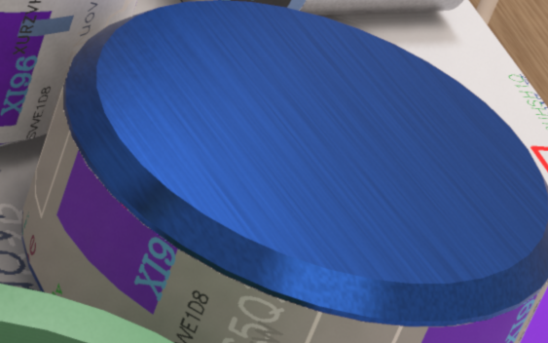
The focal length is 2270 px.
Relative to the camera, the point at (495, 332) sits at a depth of 35 centimeters.
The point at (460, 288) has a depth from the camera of 34 centimeters.
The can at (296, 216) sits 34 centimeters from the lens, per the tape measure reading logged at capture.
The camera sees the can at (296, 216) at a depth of 34 centimeters.
